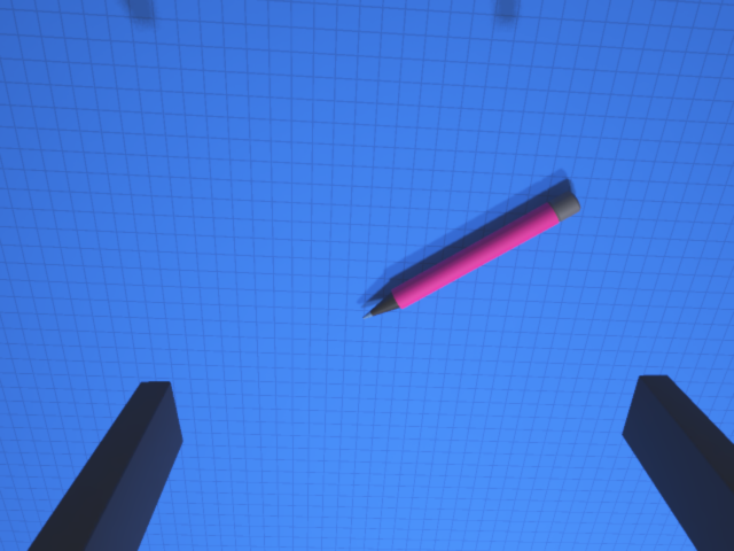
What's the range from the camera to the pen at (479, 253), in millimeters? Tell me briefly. Somewhere near 212 millimeters.
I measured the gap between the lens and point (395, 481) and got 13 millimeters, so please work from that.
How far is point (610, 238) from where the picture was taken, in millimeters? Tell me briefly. Its depth is about 221 millimeters.
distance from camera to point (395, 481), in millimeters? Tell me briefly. That 13 millimeters doesn't fit this picture. I'd estimate 275 millimeters.
